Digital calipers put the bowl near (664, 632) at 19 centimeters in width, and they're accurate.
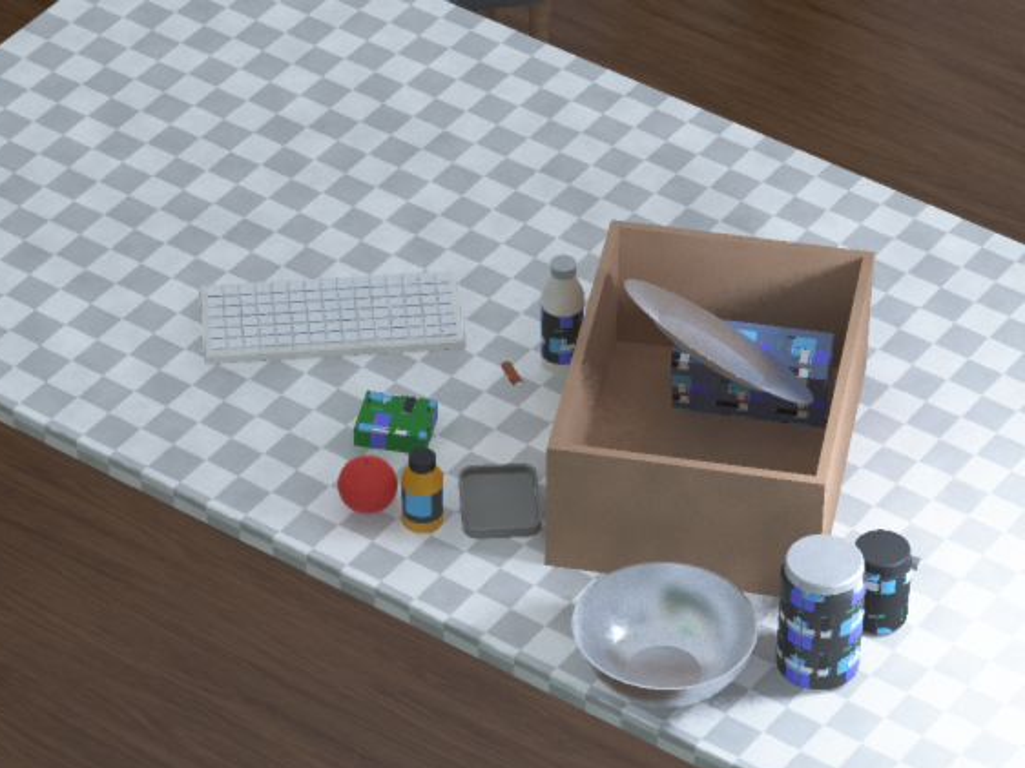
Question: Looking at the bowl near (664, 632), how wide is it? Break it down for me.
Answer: True size = 19.0 cm, as given
There's nothing to calculate: the width is 19.0 cm.
